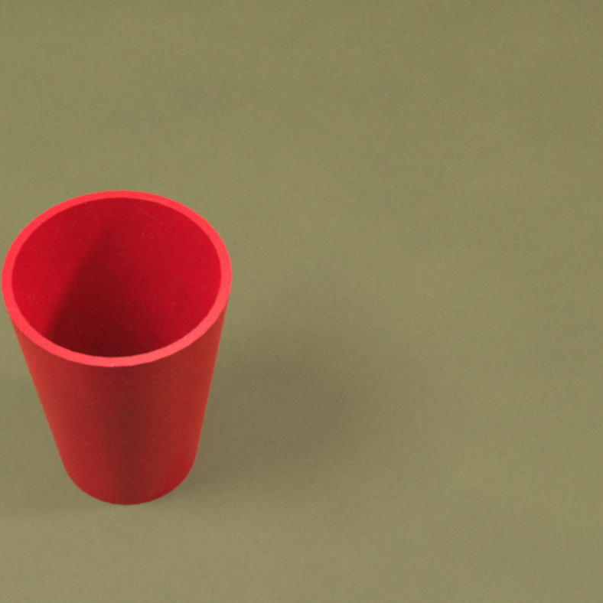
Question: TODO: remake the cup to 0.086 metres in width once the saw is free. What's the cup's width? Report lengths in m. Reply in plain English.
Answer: Probably around 0.063 metres.

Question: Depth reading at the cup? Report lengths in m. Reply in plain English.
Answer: Its depth is about 0.446 metres.

